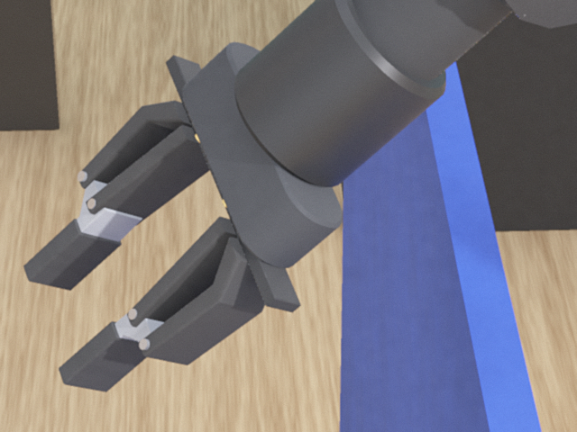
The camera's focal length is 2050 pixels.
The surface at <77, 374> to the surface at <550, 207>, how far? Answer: 195 centimetres
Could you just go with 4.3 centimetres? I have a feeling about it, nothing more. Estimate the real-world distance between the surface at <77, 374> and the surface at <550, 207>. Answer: 195 centimetres
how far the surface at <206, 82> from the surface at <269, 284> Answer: 9.2 centimetres
